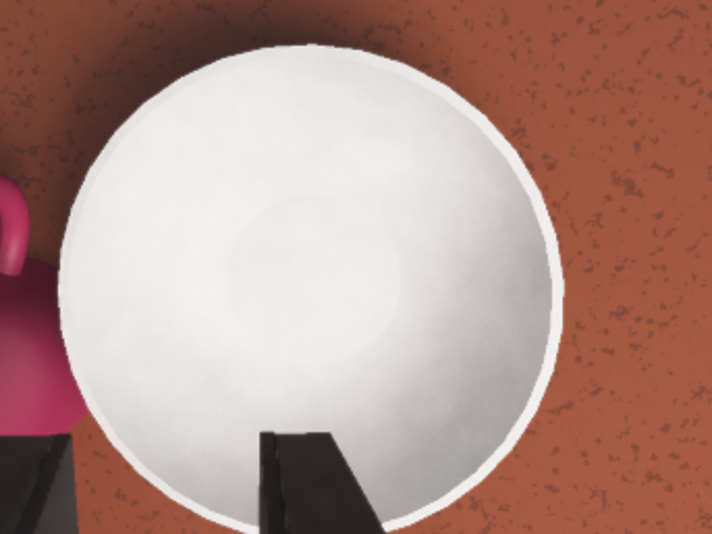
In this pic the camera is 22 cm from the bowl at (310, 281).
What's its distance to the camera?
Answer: 22 cm
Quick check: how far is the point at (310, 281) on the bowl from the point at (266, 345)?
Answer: 2.1 cm
